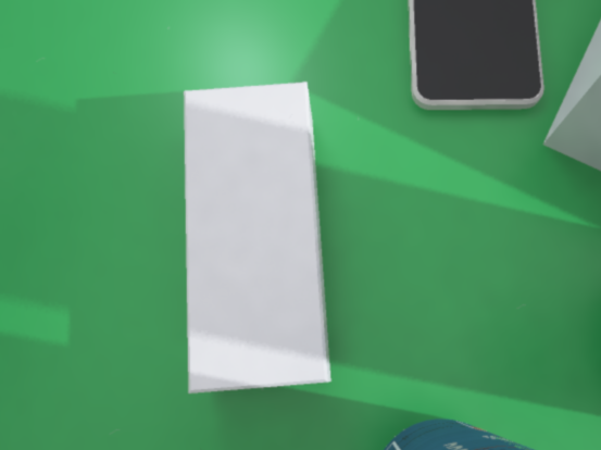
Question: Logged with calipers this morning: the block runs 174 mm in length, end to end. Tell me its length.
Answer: 174 mm.

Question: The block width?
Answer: 74 mm.

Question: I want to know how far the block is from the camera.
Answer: 296 mm.

